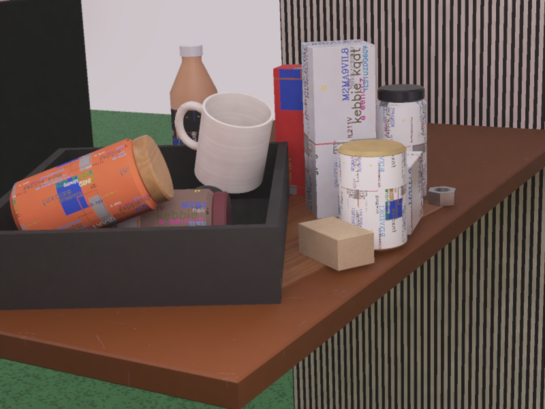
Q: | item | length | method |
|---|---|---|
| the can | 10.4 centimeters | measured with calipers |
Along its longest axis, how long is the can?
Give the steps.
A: True span = 10.4 cm (your figure)
There's nothing to calculate: the length is 10.4 cm.
